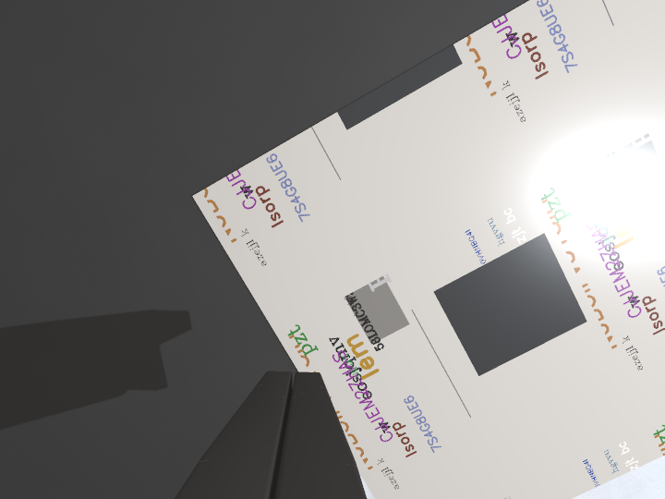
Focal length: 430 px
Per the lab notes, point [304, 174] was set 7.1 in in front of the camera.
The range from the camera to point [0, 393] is 7.8 in.
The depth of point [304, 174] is 7.1 in.
